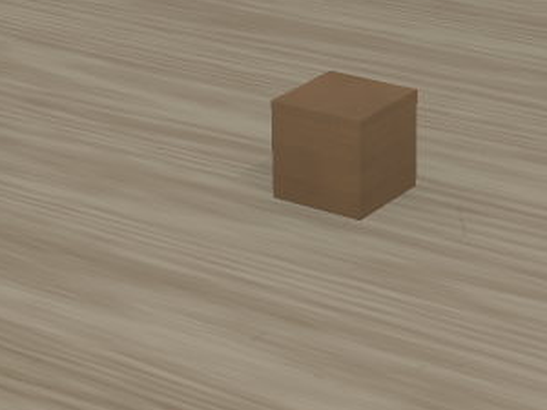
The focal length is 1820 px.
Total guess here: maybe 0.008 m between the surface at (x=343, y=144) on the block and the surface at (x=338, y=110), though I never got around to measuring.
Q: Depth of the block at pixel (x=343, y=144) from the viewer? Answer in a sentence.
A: The depth at the block at pixel (x=343, y=144) is 0.502 m.
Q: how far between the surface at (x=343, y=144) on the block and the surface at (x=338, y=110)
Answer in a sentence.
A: The vector from the surface at (x=343, y=144) on the block to the surface at (x=338, y=110) has a length of 0.01 m.
